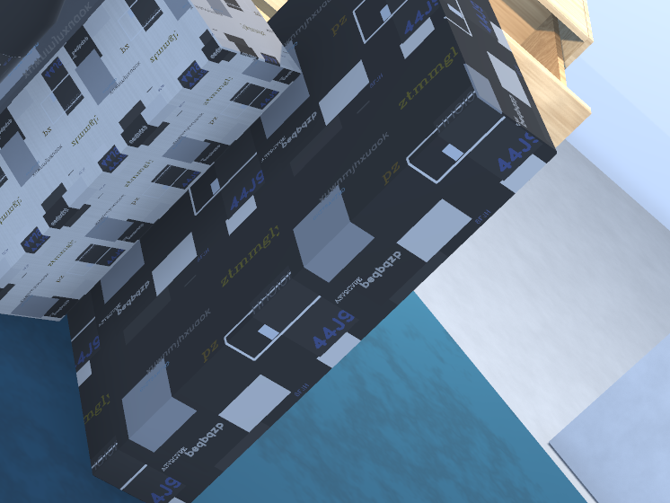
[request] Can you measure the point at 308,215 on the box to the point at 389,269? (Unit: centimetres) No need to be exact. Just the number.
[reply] 5
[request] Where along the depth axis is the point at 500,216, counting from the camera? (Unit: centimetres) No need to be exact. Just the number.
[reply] 399
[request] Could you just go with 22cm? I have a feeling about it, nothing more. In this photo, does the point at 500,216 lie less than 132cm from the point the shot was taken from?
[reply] No.
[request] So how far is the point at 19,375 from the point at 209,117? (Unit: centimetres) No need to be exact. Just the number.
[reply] 16
